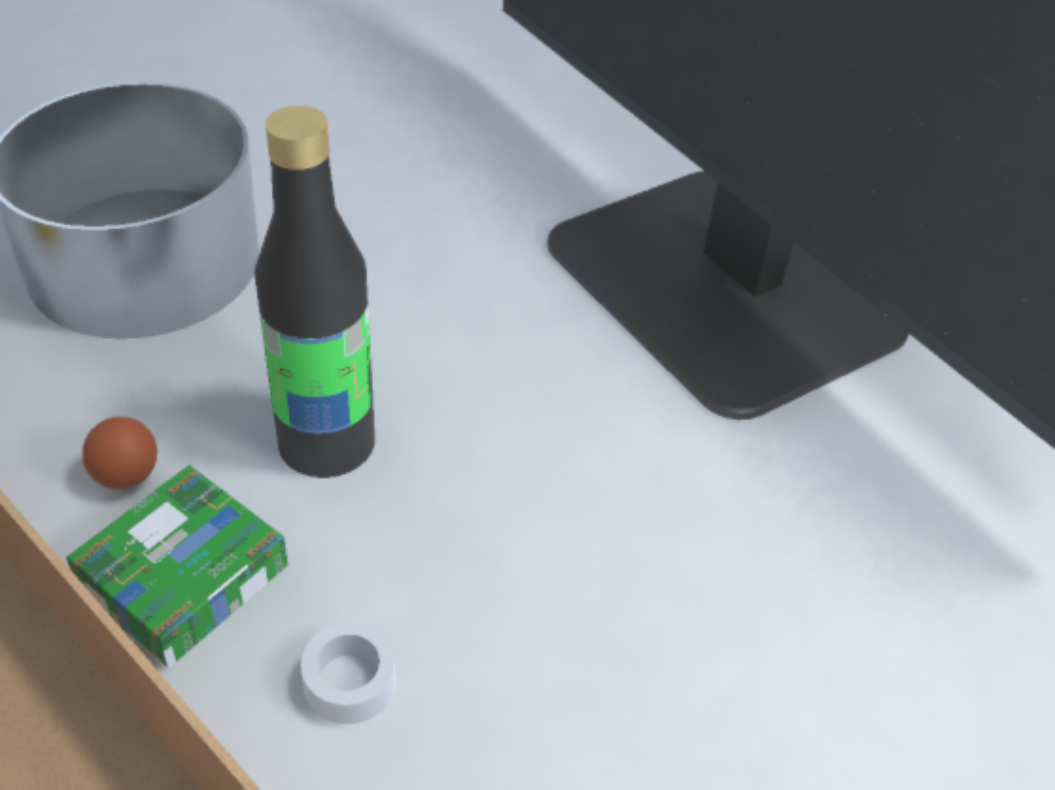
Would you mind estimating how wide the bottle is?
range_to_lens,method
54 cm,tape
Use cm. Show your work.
Distance ≈ 54.0 cm, as given
Edge pixels: (257, 295), (365, 288)
Apparent size = √((365 − 257)² + (295 − 288)²) = 108 px
Focal length ≈ 1200 px
Real size = distance × apparent size / focal length = 54.0 × 108 / 1200 = 4.9 cm
